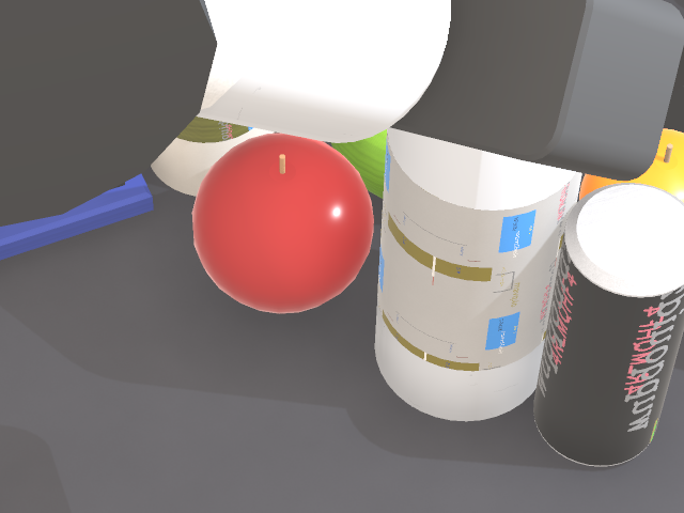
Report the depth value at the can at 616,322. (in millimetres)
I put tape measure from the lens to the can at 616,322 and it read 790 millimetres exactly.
790

